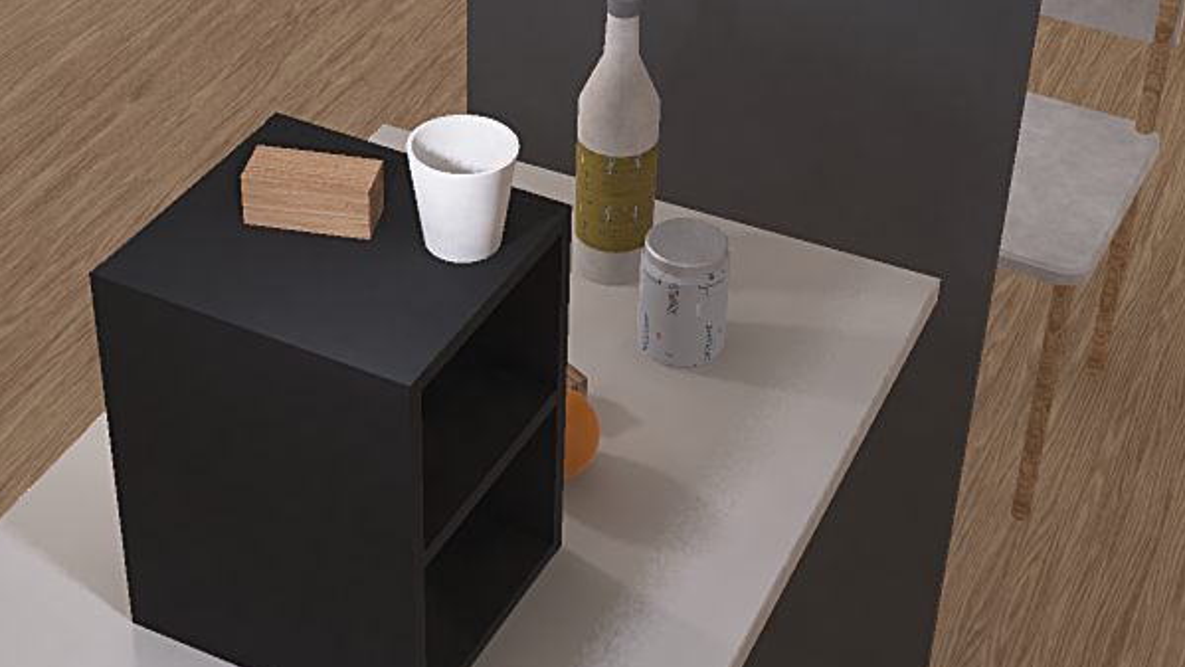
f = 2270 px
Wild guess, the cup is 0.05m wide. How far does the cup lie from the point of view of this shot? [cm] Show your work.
Physical size ≈ 6.5 cm
Edge pixels: (416, 189), (509, 189)
Apparent size = 509 − 416 = 93 px
Distance = focal length × physical size / apparent size = 2270 × 6.5 / 93 = 158.7 cm
